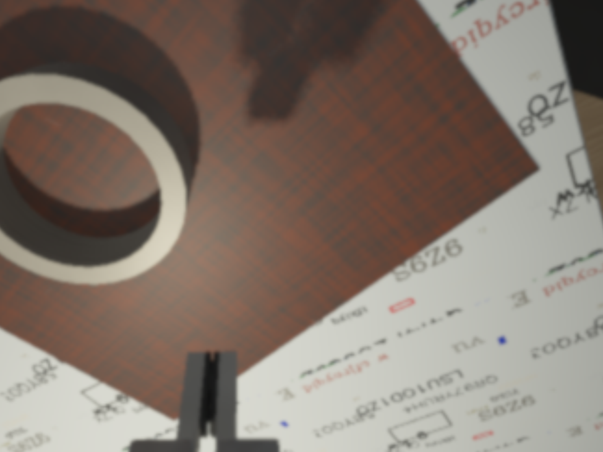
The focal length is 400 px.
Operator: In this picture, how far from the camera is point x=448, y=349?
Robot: 26.7 centimeters
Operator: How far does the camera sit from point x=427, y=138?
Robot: 18.5 centimeters
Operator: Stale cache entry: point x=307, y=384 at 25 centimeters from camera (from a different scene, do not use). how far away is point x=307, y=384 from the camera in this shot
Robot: 27.2 centimeters
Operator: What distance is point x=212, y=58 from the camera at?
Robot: 15.3 centimeters
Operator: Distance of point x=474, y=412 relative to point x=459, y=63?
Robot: 24.5 centimeters
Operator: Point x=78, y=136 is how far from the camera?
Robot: 16.1 centimeters
